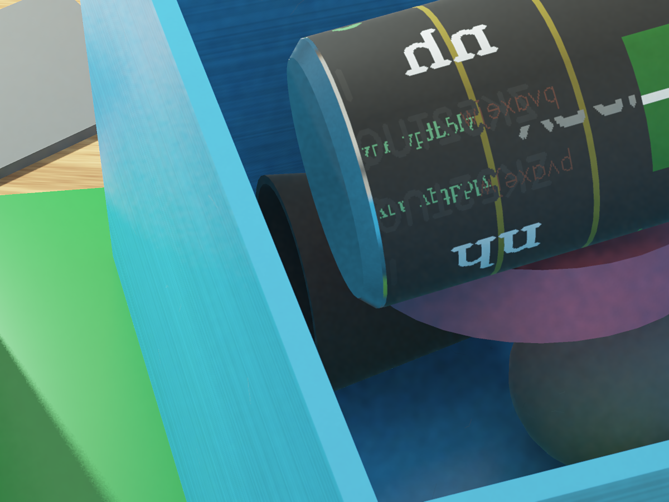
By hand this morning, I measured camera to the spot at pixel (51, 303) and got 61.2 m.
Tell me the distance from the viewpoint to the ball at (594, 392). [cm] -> Around 50.9 cm.
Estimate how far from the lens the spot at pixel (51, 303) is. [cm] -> Roughly 61.2 cm. The 61.2 m figure must have the wrong number or unit.
